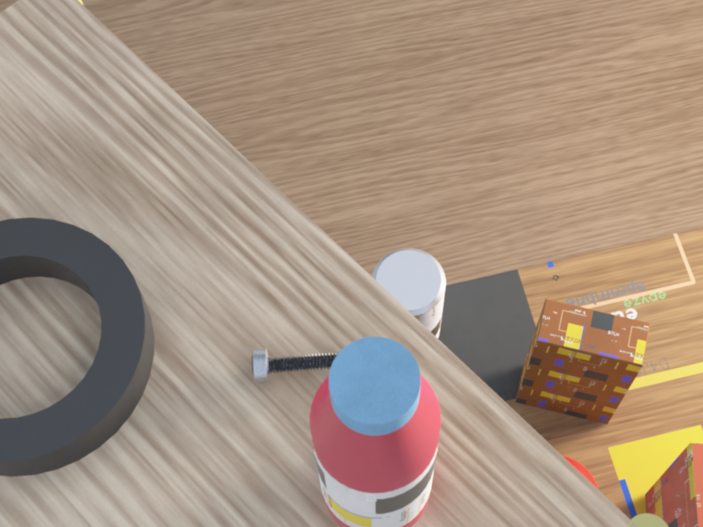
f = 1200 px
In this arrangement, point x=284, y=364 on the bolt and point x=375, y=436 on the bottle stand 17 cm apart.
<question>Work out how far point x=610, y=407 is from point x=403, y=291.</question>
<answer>I get 26.7 cm.</answer>
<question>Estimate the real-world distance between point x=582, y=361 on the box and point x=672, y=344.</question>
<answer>24.2 cm</answer>
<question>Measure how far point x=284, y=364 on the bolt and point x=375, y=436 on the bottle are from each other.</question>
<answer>I get 17 cm.</answer>
